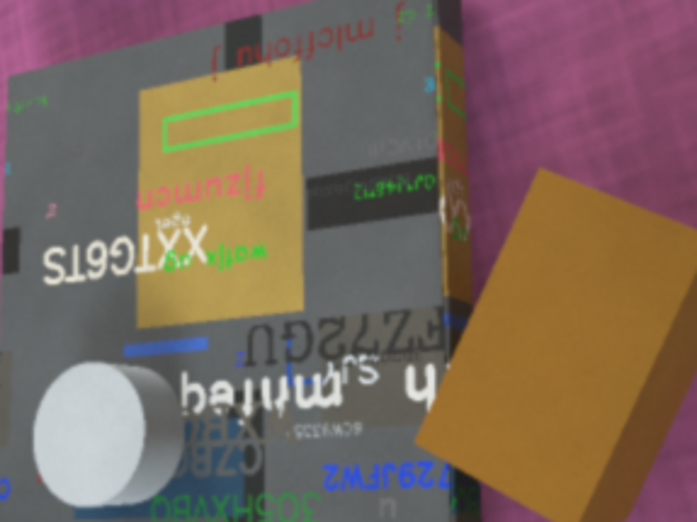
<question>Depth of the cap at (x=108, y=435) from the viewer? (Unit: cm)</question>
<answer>29.3 centimetres or so.</answer>
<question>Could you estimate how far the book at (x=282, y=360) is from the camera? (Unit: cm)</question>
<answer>It's 29 centimetres away.</answer>
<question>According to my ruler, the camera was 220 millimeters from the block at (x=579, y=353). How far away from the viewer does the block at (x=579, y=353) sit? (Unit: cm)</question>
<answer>Depth: 22 centimetres.</answer>
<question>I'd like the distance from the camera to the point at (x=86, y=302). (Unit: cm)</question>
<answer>It's 32.9 centimetres away.</answer>
